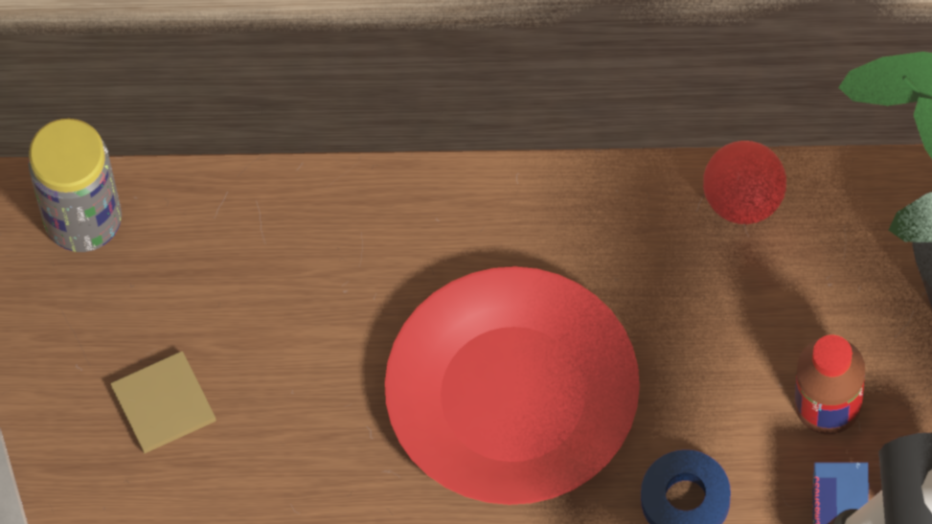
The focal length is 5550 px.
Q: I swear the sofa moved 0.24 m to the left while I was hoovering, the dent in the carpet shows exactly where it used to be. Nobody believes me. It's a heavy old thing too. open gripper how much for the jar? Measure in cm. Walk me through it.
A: Depth ≈ 433.9 cm
Edges: (35, 195), (112, 175)
Size in pixels = √((112 − 35)² + (195 − 175)²) = 80 px
Actual size = depth × size in pixels / focal length = 433.9 × 80 / 5550 = 6.3 cm
